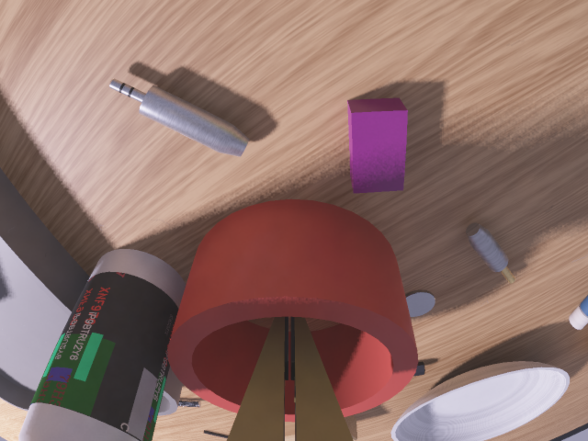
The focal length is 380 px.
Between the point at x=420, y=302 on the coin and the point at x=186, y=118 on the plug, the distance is 13.5 centimeters.
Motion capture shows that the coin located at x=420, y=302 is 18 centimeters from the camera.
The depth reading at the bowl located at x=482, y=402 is 25.8 centimeters.
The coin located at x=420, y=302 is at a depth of 18 centimeters.
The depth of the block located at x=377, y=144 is 11.8 centimeters.
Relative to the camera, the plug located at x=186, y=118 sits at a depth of 11.5 centimeters.
